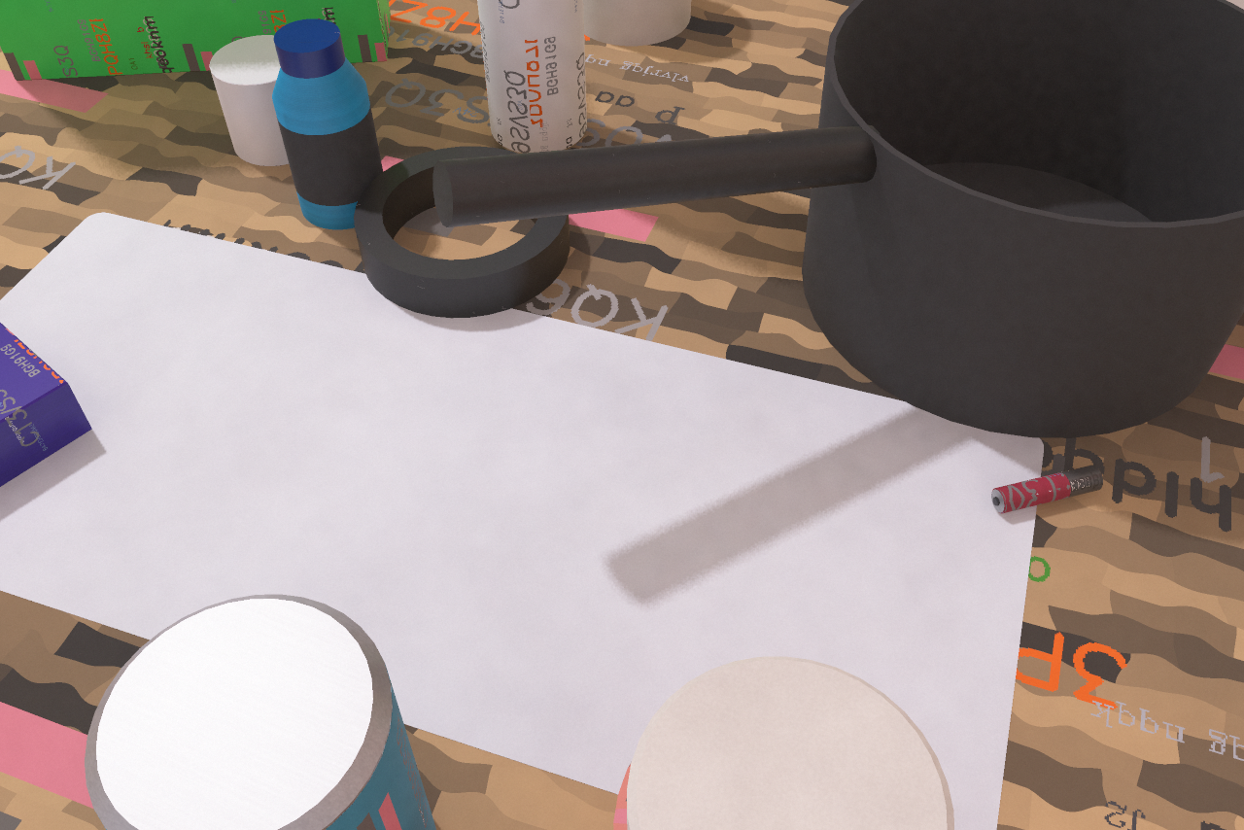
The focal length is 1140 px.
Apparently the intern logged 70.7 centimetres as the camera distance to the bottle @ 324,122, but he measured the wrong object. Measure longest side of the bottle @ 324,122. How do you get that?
Distance from the camera ≈ 55.0 cm
Endpoints: (301, 20), (353, 228)
Size in pixels = sqrt((353 - 301)^2 + (228 - 20)^2) = 214 px
Real size = distance from the camera * size in pixels / focal length = 55.0 * 214 / 1140 = 10.3 cm
